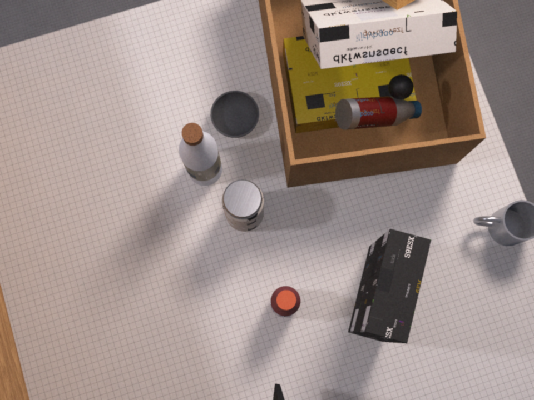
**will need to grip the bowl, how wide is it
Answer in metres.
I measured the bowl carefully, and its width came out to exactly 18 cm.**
0.18 metres

